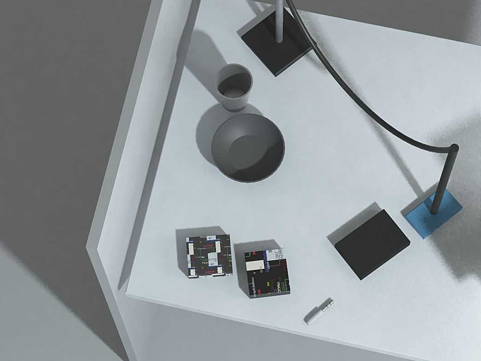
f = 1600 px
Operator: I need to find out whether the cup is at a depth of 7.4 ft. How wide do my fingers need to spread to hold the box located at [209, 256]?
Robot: About 0.3 ft
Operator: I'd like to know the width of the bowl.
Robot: About 0.5 ft
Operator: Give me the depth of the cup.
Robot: About 10.3 ft
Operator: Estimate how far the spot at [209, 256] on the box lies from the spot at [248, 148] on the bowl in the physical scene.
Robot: About 0.8 ft
